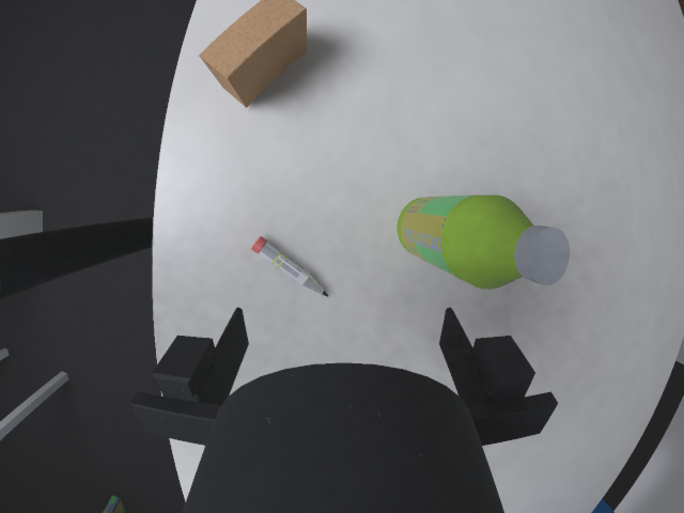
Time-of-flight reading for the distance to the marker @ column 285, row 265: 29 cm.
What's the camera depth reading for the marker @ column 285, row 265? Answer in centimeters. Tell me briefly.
The depth is 29 centimetres.
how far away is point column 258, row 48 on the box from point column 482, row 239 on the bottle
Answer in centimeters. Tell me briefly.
I get 20.7 centimetres.
